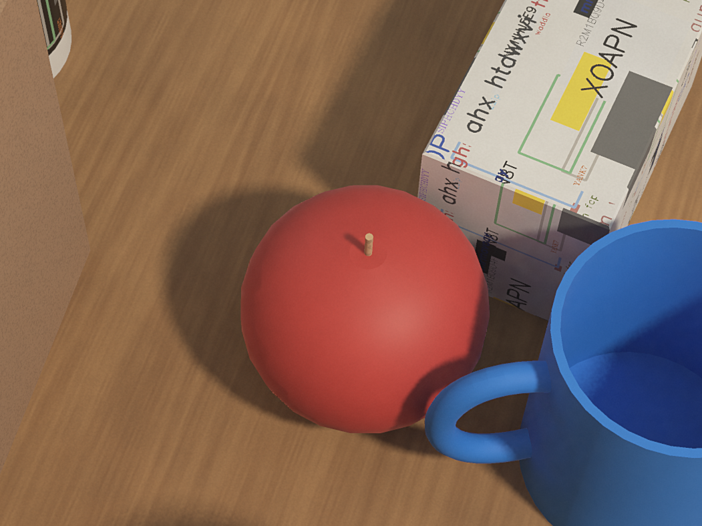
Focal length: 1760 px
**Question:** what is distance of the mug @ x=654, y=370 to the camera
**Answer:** Maybe 0.626 m.

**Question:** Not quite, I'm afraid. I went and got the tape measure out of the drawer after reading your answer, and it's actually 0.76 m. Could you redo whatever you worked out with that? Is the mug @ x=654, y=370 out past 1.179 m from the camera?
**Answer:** No

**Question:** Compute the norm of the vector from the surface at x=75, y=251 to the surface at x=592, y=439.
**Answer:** I get 0.249 m.

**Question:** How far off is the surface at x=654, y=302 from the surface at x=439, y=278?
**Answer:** I get 0.098 m.

